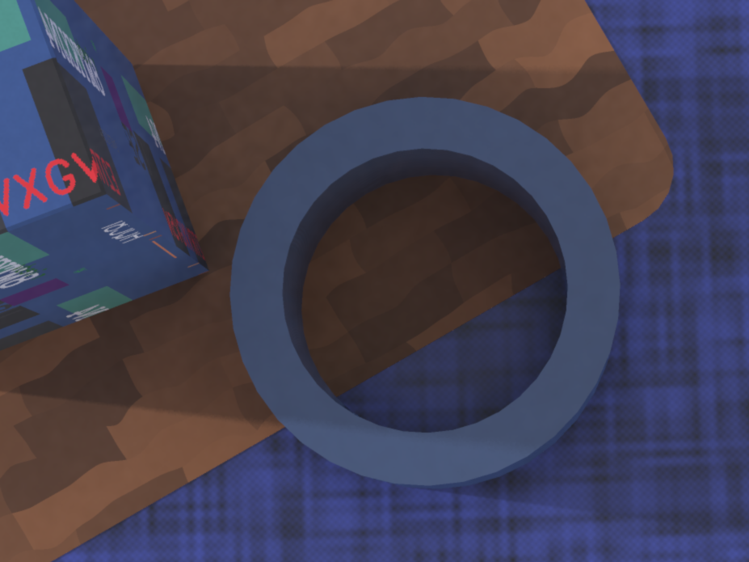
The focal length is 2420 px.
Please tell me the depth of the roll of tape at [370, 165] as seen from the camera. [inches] 25.8
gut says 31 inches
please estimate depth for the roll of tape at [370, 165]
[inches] 25.8
